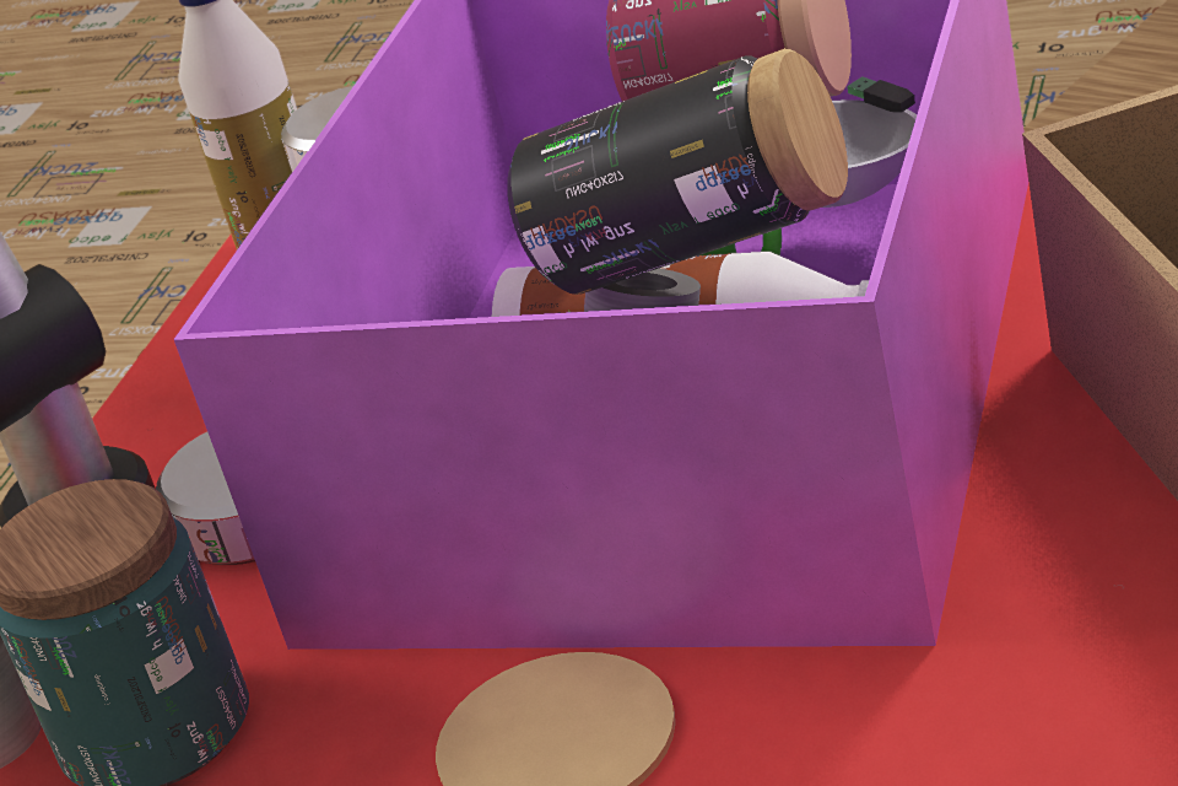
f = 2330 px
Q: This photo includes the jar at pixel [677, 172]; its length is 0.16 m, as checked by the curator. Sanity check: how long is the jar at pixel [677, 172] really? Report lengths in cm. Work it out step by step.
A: Actual size ≈ 16.0 cm, as given
No estimate is needed, so the answer is 16.0 cm.
